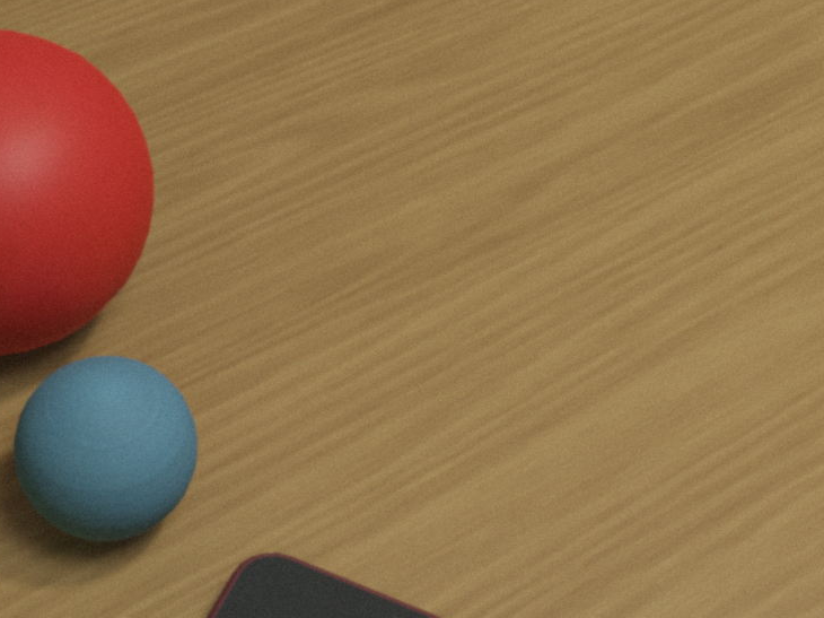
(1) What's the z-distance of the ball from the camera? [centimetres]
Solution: Approx. 37.4 centimeters.
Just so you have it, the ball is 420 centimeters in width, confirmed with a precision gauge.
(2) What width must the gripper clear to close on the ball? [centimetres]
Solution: It looks closer to 3.9 centimeters, so I'd double-check that 420 centimeters.
